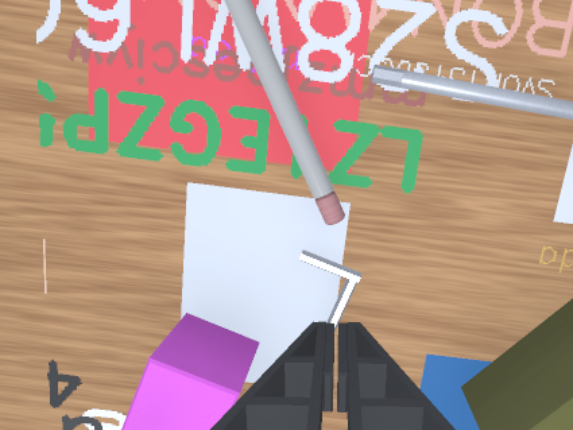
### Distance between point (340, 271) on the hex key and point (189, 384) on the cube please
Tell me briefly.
I'd say 65 mm.

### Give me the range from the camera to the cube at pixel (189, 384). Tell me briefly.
Its depth is about 136 mm.

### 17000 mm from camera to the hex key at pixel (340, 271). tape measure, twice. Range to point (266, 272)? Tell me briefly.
Roughly 158 mm.

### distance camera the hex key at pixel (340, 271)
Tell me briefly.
Roughly 149 mm. The 17000 mm figure must have the wrong number or unit.

